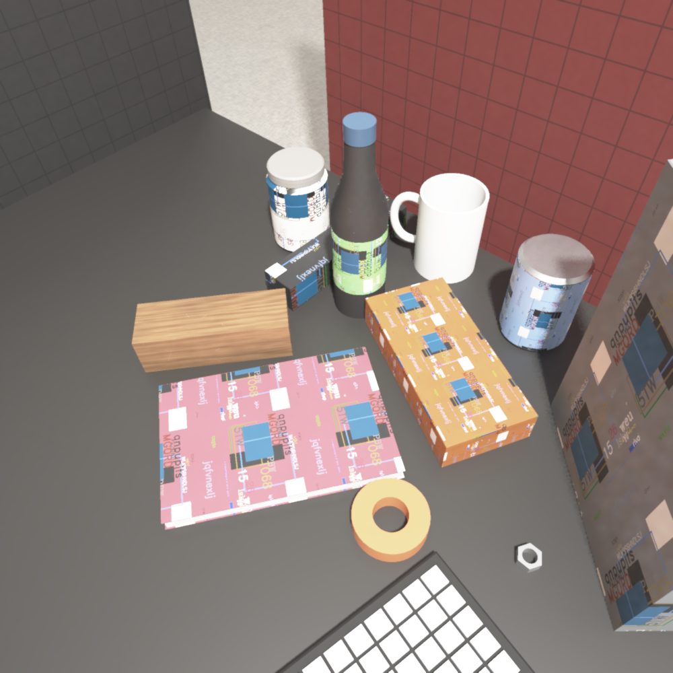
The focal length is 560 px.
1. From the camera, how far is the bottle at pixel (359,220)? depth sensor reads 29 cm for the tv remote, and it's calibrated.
55.3 cm.
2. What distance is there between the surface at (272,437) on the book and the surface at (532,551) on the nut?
25.2 cm.
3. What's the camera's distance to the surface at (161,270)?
72.5 cm.
